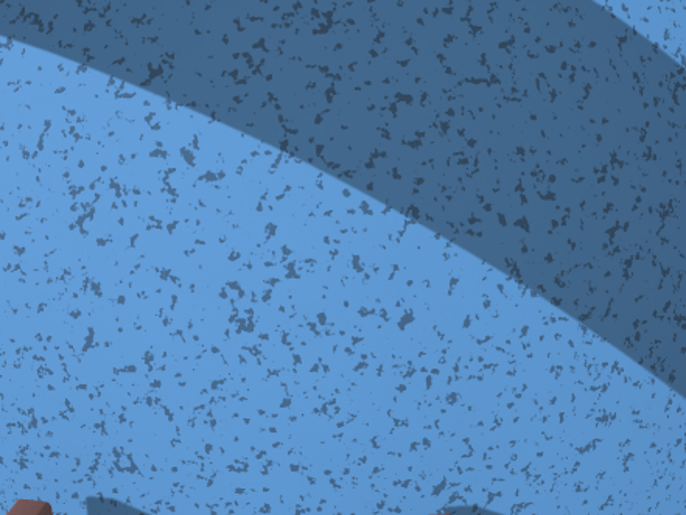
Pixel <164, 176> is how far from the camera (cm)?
11.2 cm
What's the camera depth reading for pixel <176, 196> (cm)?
11.2 cm
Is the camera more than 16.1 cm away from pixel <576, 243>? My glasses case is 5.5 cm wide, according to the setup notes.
No
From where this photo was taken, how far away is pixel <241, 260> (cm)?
11.5 cm
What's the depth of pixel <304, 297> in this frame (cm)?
11.6 cm
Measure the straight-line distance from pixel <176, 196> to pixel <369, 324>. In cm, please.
4.7 cm
